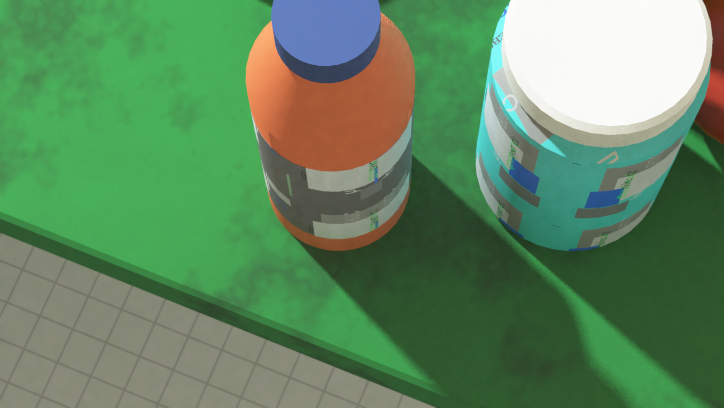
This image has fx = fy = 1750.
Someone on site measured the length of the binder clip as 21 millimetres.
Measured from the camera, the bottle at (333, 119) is 502 millimetres away.
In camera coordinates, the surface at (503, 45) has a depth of 511 millimetres.
